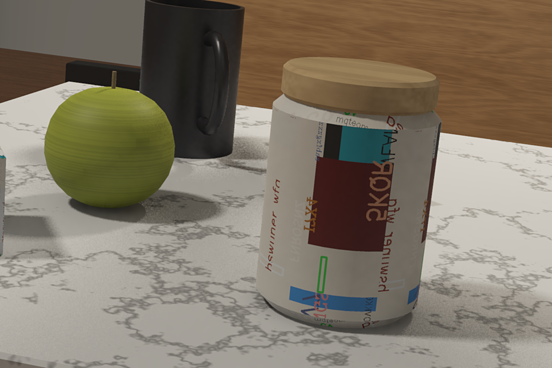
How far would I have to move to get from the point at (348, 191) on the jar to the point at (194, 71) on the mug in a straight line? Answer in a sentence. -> The point at (348, 191) on the jar and the point at (194, 71) on the mug are 32.9 cm apart.
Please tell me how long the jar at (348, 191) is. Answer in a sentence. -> The overall length of the jar at (348, 191) works out to 13 cm.
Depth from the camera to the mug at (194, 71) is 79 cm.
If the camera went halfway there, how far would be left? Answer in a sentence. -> That would be 39.5 cm.
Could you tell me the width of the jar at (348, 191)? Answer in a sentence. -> The jar at (348, 191) measures 7.7 cm across.
